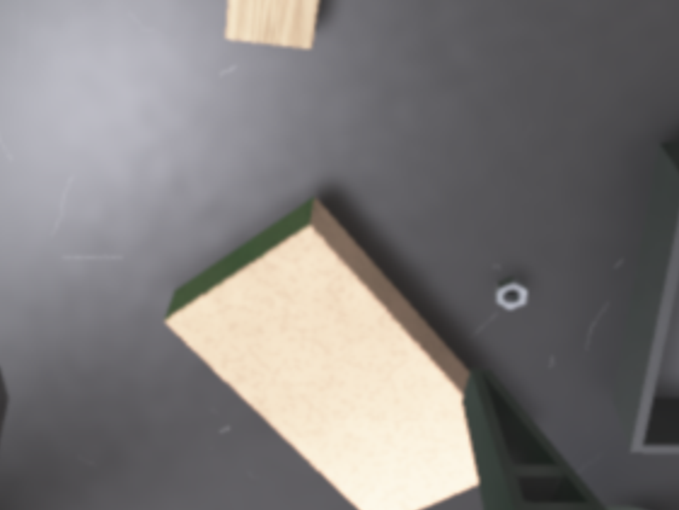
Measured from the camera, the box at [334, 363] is 40.7cm away.
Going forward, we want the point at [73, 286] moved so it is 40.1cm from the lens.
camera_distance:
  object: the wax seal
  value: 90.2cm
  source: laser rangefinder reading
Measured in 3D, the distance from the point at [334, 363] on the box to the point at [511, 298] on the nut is 9cm.
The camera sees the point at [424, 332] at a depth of 41.5cm.
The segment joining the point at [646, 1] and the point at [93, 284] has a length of 28.1cm.
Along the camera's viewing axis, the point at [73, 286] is 42.2cm out.
